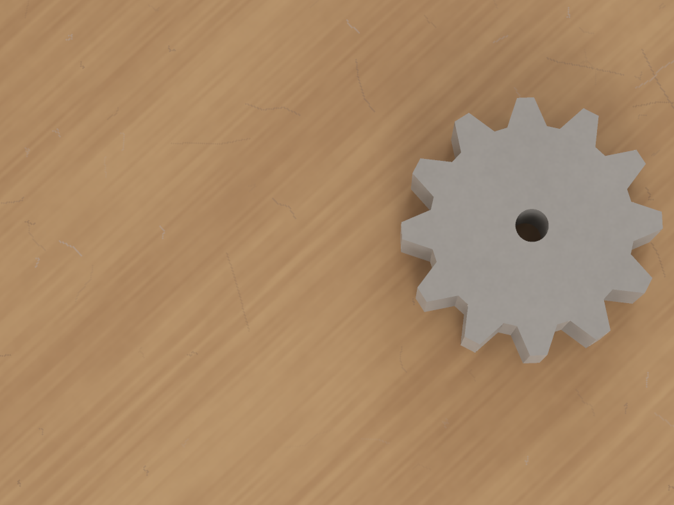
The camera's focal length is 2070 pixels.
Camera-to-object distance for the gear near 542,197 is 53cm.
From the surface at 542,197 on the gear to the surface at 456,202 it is 2.2cm.
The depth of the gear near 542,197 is 53cm.
